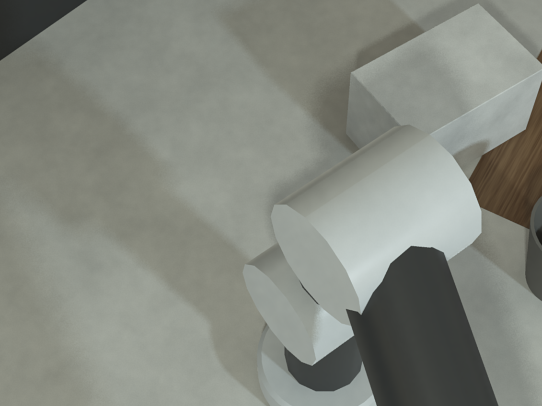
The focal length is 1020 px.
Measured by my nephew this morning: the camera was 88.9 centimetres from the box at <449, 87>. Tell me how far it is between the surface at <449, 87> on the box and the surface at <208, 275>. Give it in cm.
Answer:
26.7 centimetres
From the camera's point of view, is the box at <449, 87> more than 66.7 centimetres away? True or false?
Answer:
true
